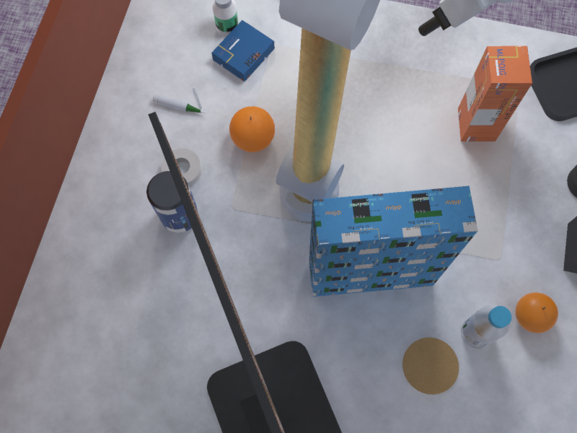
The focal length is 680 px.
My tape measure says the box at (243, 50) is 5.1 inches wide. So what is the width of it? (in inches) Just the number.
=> 5.1
